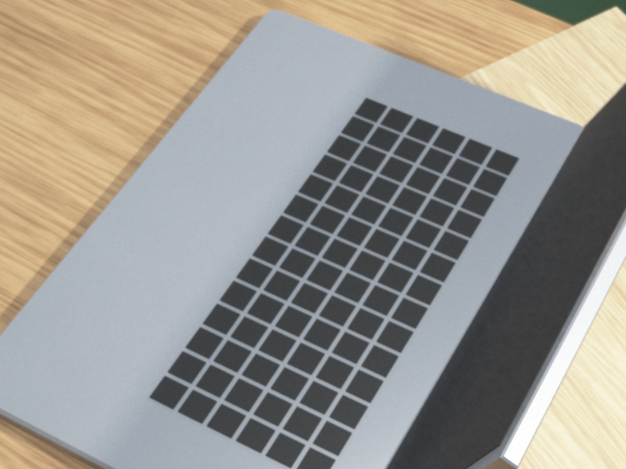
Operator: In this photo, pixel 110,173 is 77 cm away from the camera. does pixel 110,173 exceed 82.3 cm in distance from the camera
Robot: no
